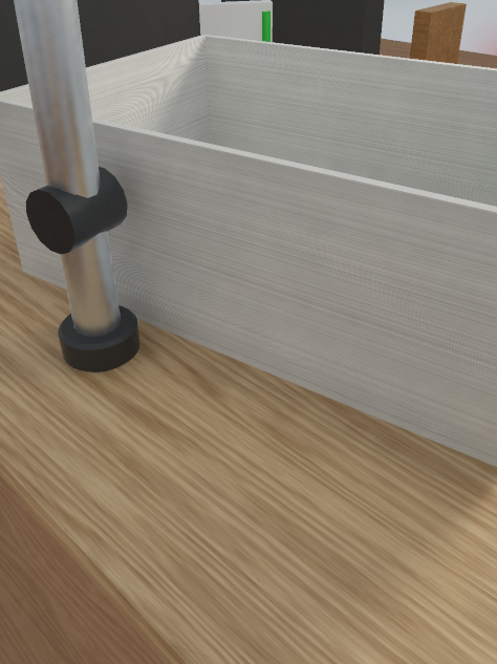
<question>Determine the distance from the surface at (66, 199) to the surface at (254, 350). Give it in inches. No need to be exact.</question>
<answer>9 inches</answer>
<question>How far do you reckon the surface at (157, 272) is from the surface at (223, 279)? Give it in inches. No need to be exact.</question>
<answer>3 inches</answer>
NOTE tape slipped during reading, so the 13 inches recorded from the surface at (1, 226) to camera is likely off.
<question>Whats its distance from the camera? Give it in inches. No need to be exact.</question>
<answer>36 inches</answer>
